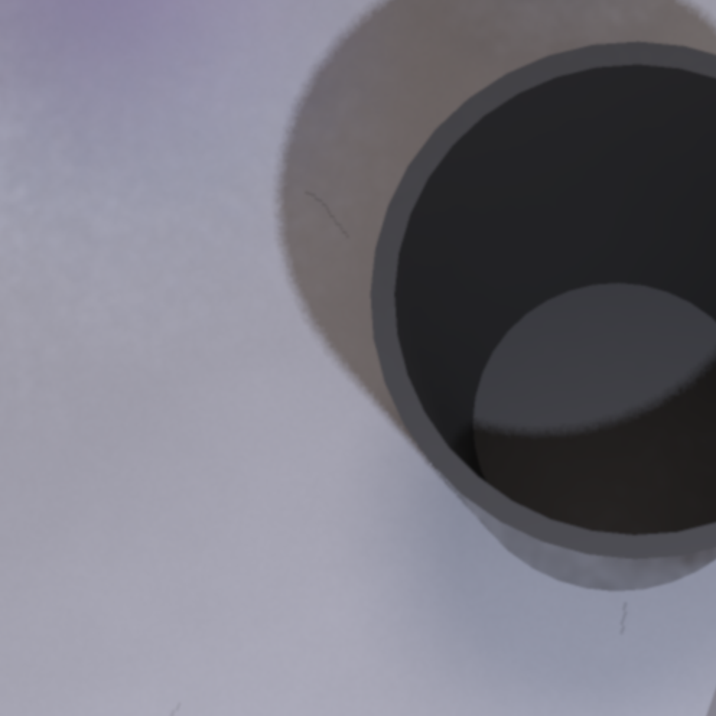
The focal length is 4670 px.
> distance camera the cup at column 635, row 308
660mm.
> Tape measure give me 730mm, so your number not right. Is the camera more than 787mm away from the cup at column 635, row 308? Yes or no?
No.
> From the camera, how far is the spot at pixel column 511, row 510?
639mm.
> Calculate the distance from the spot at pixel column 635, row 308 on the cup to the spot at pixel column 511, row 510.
98mm.
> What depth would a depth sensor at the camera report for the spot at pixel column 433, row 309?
680mm.
